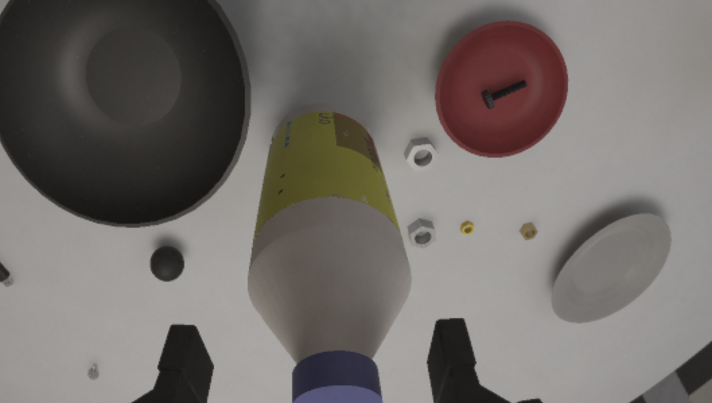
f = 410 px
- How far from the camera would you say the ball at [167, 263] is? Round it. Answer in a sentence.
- It's roughly 11 inches from the lens.
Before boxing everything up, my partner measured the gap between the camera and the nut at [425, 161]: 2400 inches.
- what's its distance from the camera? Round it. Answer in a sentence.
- It looks closer to 11 inches, so I'd double-check that 2400 inches.
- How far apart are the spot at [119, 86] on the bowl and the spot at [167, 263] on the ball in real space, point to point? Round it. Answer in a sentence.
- They're about 5 inches apart.
